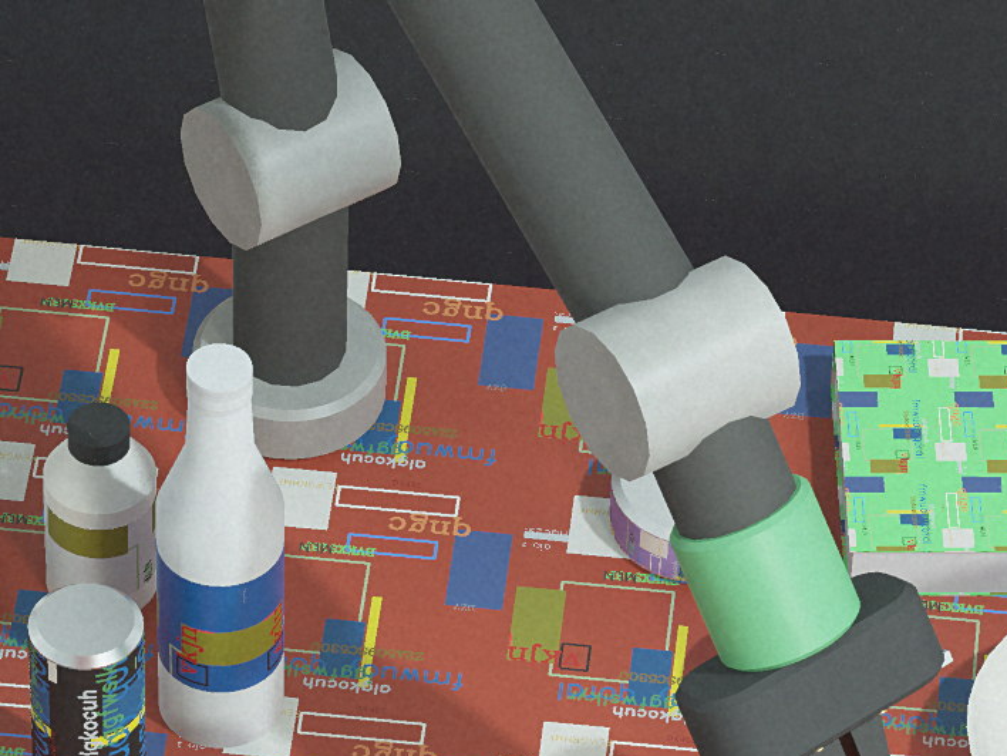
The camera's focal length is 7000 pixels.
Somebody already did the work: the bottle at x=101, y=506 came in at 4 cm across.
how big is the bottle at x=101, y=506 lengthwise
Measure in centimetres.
About 7 cm.
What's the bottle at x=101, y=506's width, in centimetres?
4 cm.
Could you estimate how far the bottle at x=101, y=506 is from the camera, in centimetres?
About 253 cm.
